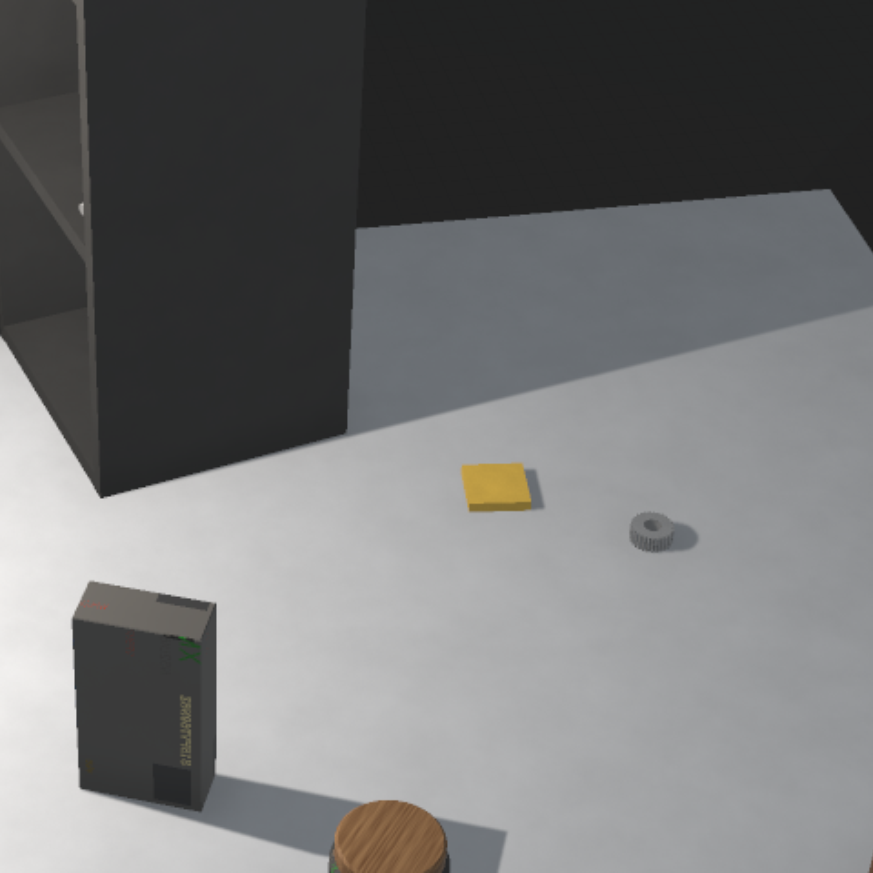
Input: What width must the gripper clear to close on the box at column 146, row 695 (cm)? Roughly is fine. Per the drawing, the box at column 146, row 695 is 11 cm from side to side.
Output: 11 cm
